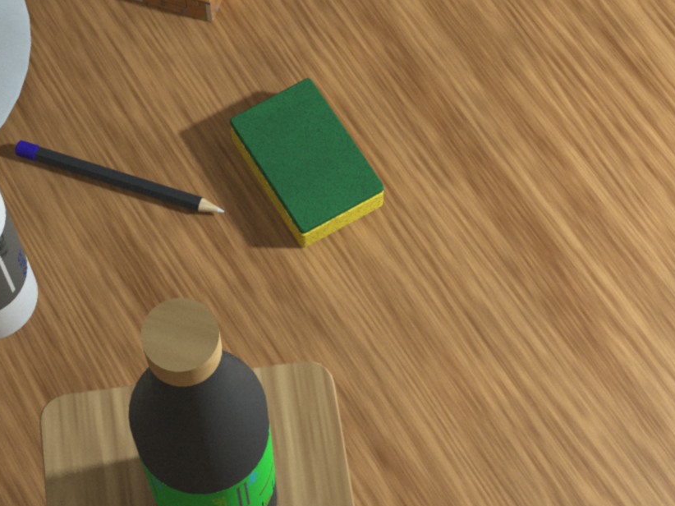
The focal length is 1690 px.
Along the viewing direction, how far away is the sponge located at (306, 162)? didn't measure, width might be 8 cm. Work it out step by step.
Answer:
Physical span: about 6.3 cm
Edge pixels: (264, 189), (348, 134)
Span in pixels = sqrt((348 - 264)^2 + (189 - 134)^2) = 100 px
Distance = focal length * physical span / span in pixels = 1690 * 6.3 / 100 = 106.5 cm
